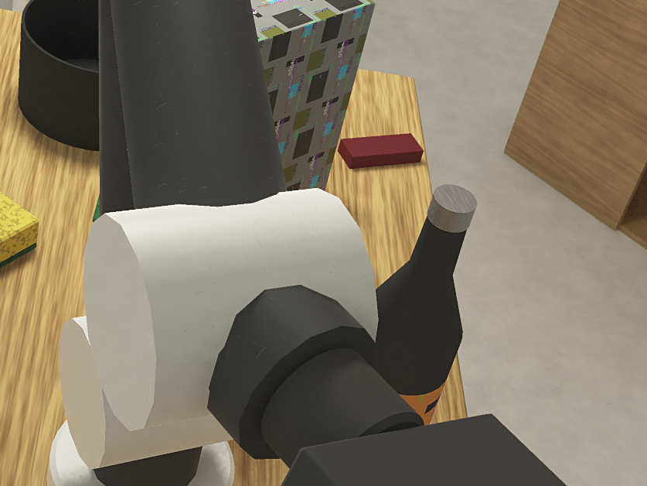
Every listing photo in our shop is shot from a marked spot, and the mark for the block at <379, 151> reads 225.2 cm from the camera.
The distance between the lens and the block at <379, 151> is 225.2 cm.
